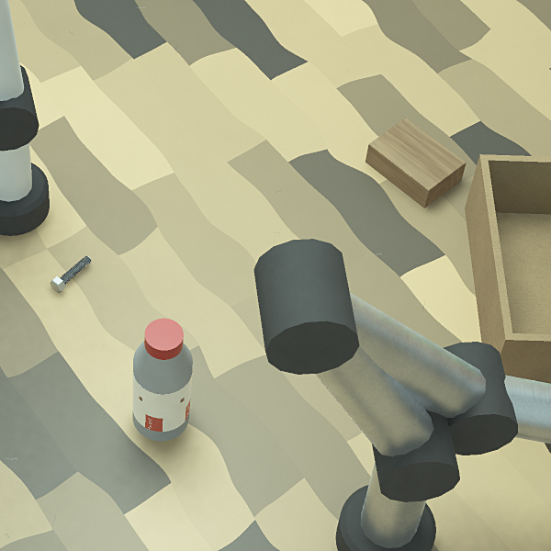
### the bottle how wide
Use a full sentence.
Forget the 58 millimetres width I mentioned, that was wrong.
The span of the bottle from edge to edge is 45 millimetres.

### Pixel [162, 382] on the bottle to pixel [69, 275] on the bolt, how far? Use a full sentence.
The Euclidean distance from pixel [162, 382] on the bottle to pixel [69, 275] on the bolt measures 196 millimetres.

